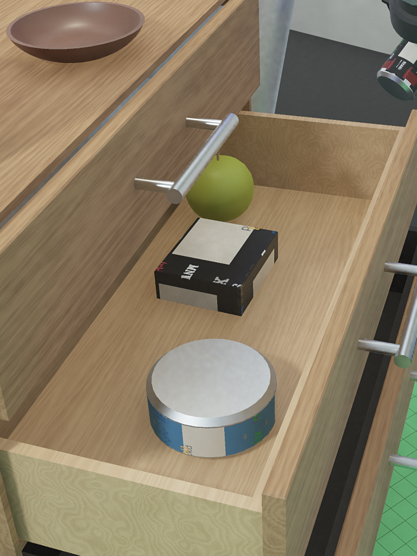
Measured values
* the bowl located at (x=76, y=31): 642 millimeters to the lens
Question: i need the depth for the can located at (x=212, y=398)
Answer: ~559 millimeters.

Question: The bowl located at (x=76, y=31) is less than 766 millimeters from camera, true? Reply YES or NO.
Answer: YES.

